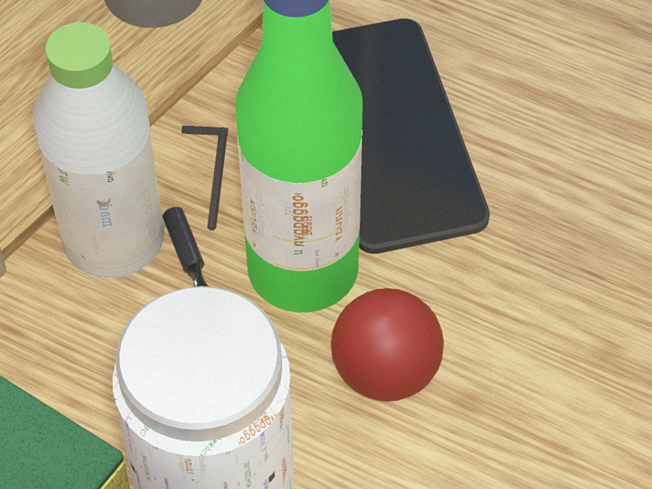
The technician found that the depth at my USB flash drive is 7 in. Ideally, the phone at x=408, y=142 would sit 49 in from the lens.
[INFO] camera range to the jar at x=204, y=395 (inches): 28.5
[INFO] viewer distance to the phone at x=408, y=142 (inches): 37.4
